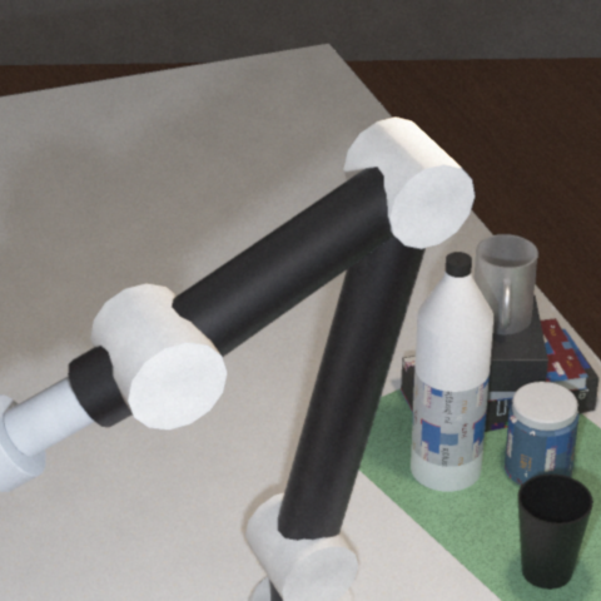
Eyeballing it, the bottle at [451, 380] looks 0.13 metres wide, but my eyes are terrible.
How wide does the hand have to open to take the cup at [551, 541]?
0.07 metres

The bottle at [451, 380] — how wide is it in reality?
0.09 metres

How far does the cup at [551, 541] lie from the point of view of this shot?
1.78 metres

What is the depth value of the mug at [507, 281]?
1.96 metres

